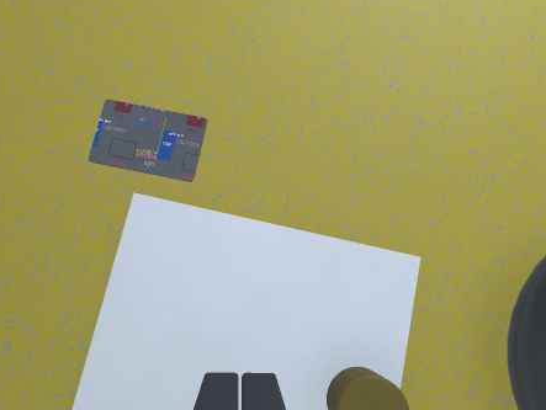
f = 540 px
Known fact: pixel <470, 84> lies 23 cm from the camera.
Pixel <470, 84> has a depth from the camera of 23 cm.
